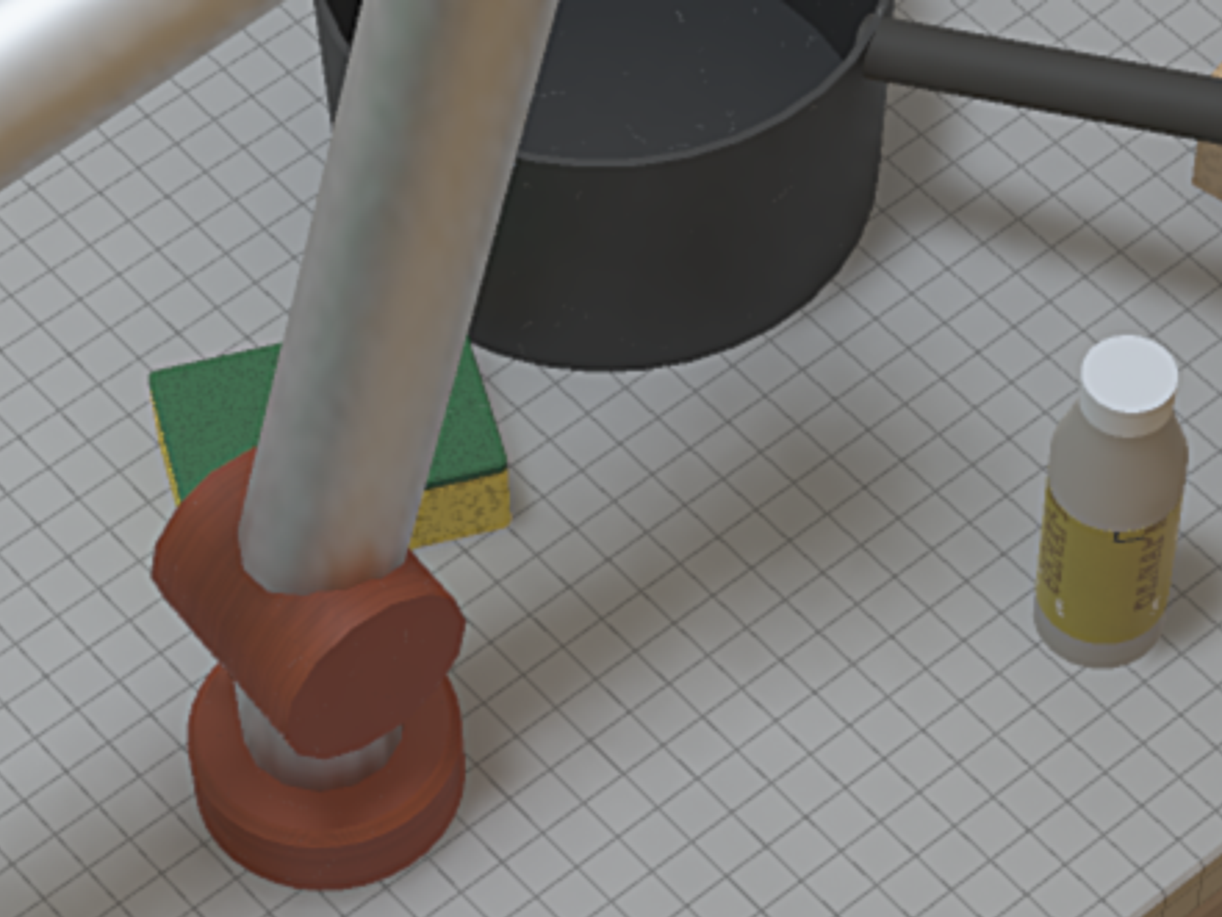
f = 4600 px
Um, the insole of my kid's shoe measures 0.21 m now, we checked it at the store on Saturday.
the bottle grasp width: 0.04 m
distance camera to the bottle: 1.45 m
